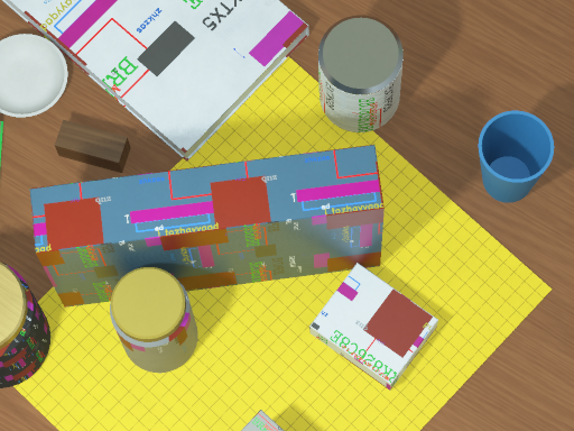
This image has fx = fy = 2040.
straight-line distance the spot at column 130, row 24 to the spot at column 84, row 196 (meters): 0.27
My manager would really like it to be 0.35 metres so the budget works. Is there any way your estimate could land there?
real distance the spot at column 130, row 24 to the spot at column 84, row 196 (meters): 0.27
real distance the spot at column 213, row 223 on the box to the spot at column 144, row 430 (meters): 0.24
